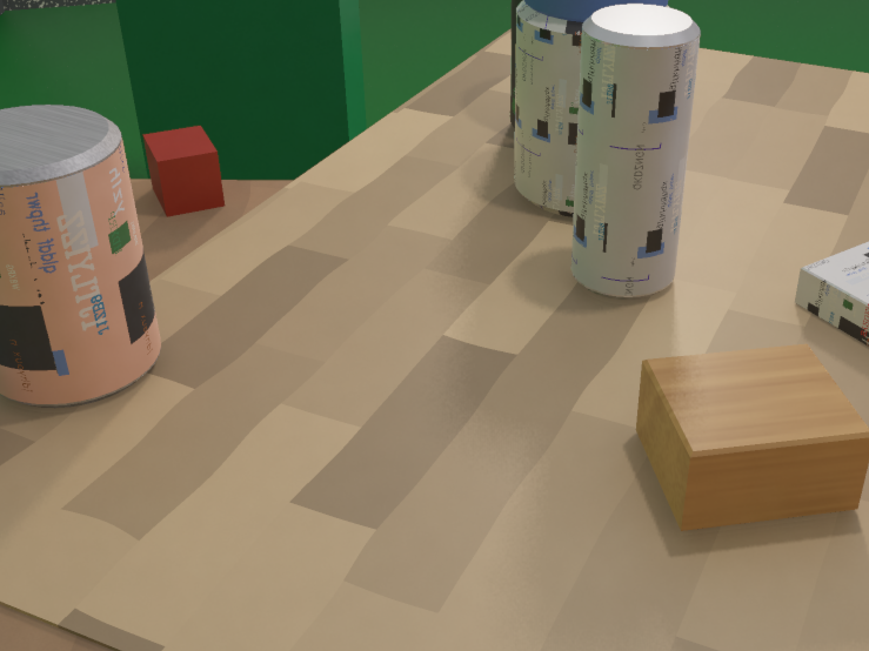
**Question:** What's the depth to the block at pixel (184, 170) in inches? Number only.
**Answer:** 24.3

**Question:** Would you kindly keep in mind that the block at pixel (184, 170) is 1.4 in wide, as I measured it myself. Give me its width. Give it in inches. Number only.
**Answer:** 1.4

